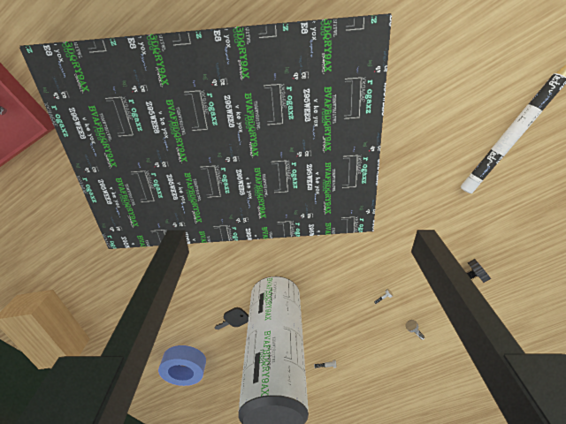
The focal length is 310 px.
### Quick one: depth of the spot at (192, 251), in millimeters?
318 mm.

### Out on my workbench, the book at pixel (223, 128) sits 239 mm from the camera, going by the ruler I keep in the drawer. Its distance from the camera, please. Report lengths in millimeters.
239 mm.

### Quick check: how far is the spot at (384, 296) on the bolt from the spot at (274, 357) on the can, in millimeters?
162 mm.

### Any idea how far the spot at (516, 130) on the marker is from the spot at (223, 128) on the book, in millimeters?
242 mm.

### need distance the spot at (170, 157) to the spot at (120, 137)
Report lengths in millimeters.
39 mm.

